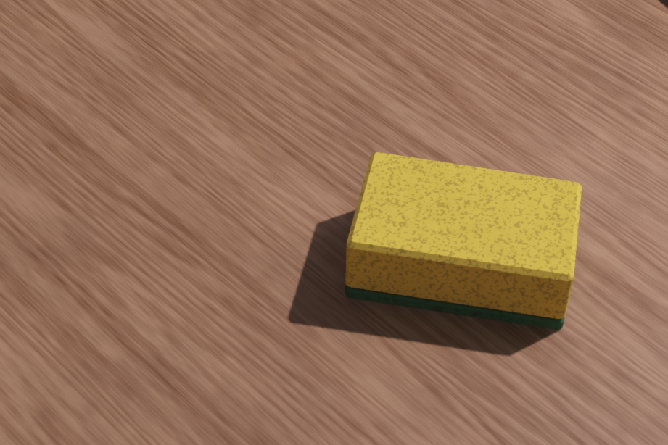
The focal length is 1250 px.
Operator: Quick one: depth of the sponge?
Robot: Approximately 526 millimeters.
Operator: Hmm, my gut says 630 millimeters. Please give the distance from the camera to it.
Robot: Approximately 526 millimeters.
